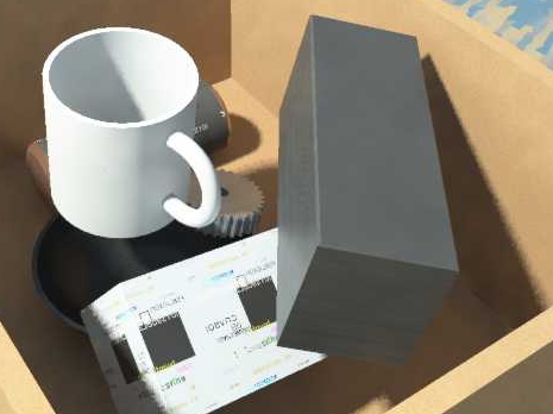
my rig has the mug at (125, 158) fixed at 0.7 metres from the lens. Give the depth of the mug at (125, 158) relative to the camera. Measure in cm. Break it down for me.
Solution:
Distance ≈ 70.0 cm (given)
There's nothing to calculate: the depth is 70.0 cm.
